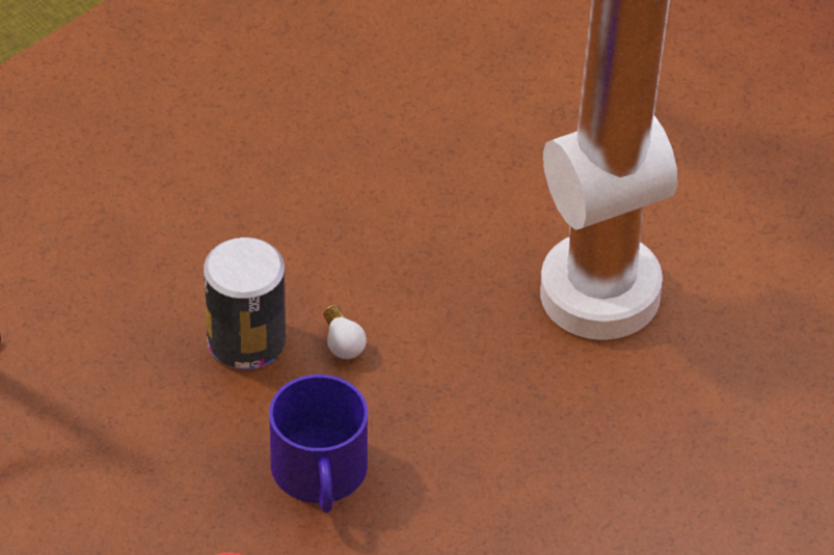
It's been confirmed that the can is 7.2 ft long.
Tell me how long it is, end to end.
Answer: 7.2 ft can't be right. It looks like about 0.4 ft.
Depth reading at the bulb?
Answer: Looks like 11.6 ft.
